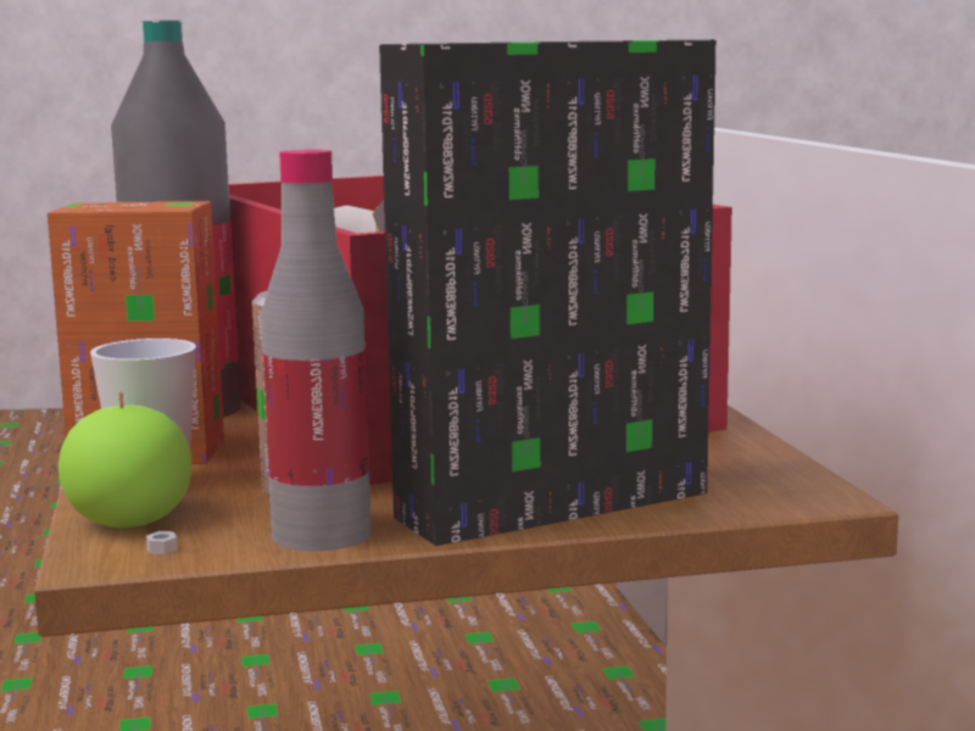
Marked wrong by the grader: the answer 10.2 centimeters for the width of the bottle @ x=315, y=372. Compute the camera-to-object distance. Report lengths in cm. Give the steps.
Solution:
Physical size ~ 5.9 cm
Opposite edges: (262, 352), (364, 348)
Size in the image = sqrt((364 - 262)**2 + (352 - 348)**2) = 102 px
Focal length ~ 1420 px
Distance = focal length * physical size / size in the image = 1420 * 5.9 / 102 = 82.1 cm
